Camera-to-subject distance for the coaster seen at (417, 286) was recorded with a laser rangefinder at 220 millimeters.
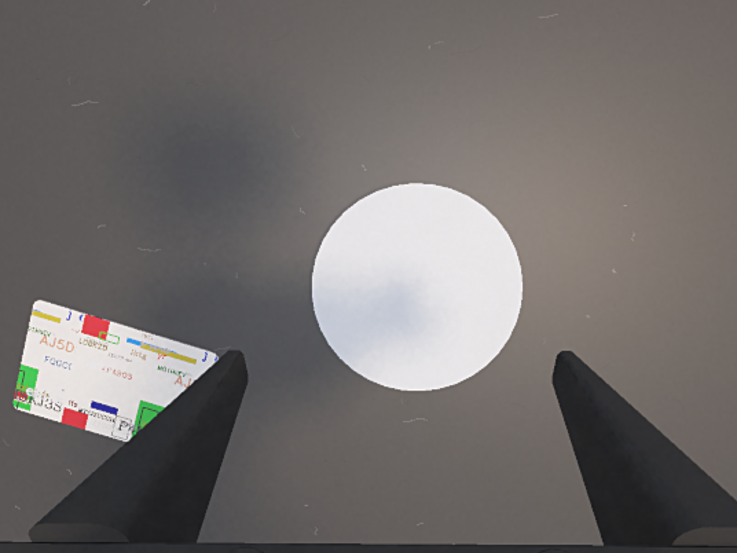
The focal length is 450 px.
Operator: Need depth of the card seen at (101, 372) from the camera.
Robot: 244 millimeters.
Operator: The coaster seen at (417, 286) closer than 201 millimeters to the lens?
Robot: No.
